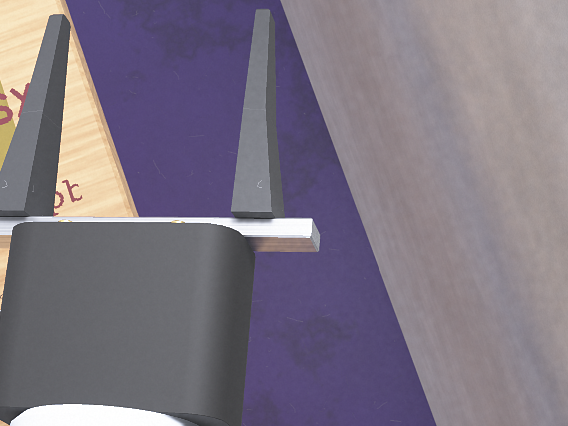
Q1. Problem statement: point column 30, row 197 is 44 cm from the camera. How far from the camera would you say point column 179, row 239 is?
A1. 41.4 cm

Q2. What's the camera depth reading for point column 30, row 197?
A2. 44 cm

